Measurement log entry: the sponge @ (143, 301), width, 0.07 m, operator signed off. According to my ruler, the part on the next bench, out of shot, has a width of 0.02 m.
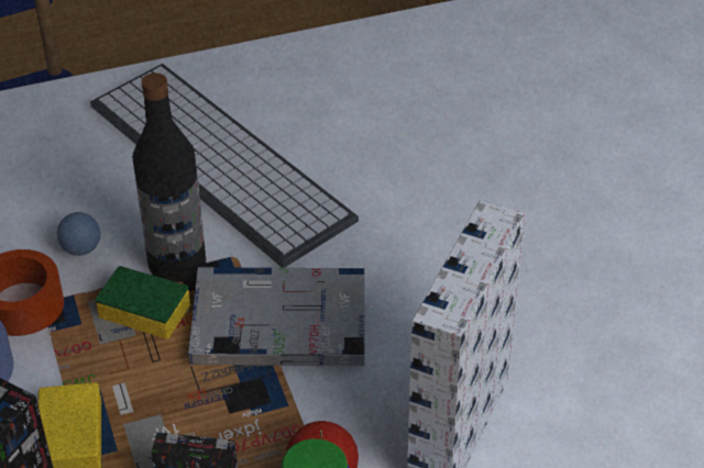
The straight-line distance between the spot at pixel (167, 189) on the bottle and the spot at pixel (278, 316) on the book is 0.2 m.
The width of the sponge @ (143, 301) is 0.07 m.
